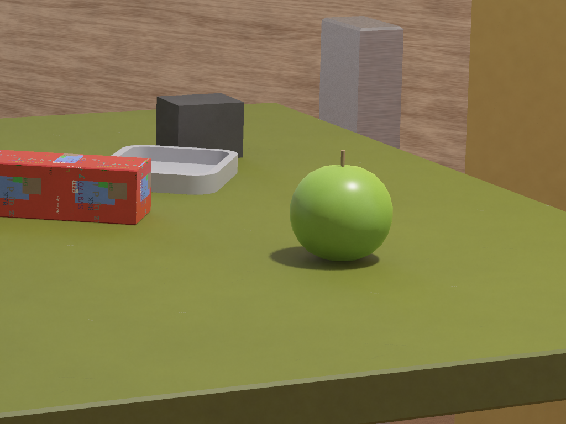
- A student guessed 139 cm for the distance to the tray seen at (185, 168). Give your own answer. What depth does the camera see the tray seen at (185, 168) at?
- 177 cm
